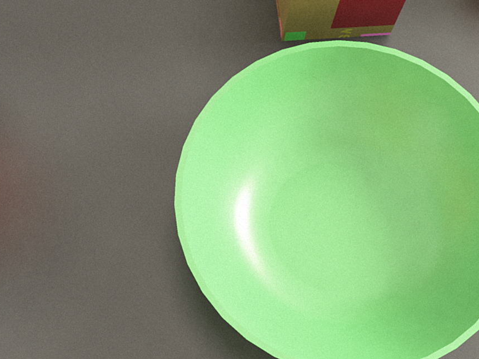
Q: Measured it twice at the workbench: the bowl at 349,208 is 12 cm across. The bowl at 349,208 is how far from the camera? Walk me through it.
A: Actual span = 12.0 cm (your figure)
Edge pixels: (224, 84), (474, 333)
Span in the image = √((474 - 224)² + (333 - 84)²) = 353 px
Focal length ≈ 870 px
Depth = focal length · actual span / span in the image = 870 · 12.0 / 353 = 29.6 cm
